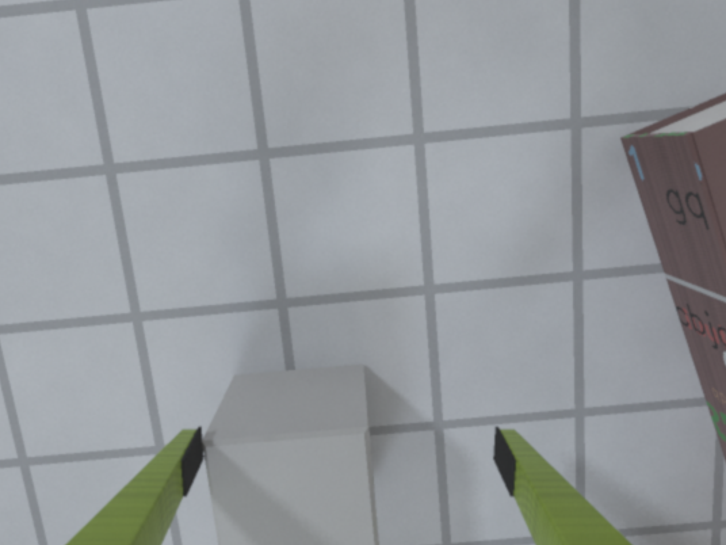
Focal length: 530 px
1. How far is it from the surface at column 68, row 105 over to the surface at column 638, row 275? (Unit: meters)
0.172
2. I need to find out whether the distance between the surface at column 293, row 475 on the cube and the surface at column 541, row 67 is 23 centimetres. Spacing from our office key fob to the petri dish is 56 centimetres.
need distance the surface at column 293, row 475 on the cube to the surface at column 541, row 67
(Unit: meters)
0.125
